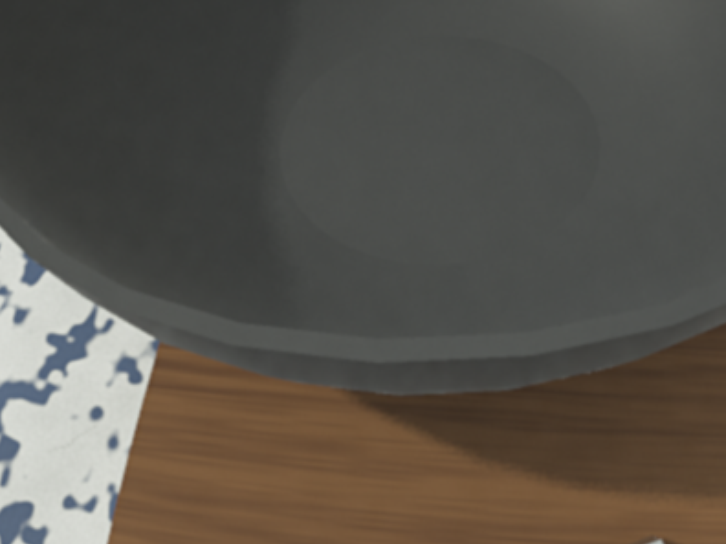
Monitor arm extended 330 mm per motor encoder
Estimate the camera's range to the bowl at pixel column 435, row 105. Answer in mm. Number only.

199

